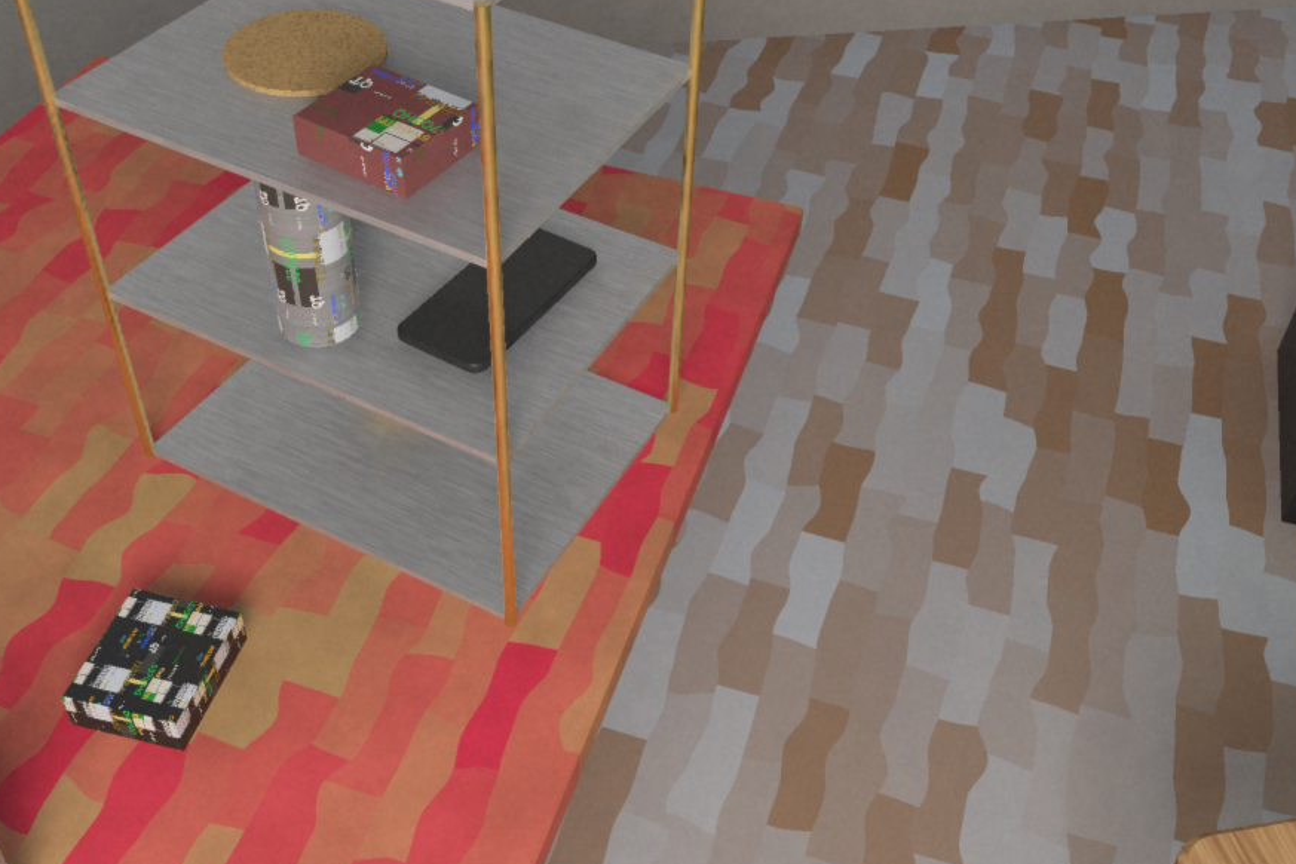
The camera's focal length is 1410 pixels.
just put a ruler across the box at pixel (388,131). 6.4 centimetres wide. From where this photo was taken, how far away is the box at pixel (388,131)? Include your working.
True size ≈ 6.4 cm (as stated)
Edge pixels: (315, 101), (459, 159)
Size in the image = √((459 − 315)² + (159 − 101)²) = 155 px
Distance from the camera = focal length × true size ÷ size in the image = 1410 × 6.4 ÷ 155 = 58.2 cm
